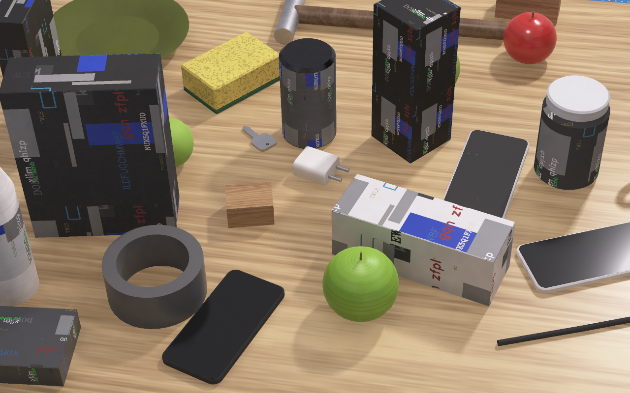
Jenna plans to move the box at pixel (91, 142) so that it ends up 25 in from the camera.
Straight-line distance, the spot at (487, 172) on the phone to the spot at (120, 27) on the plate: 22.1 in.
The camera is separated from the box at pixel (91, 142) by 48.3 in.
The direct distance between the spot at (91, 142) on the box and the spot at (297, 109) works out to 10.4 in.
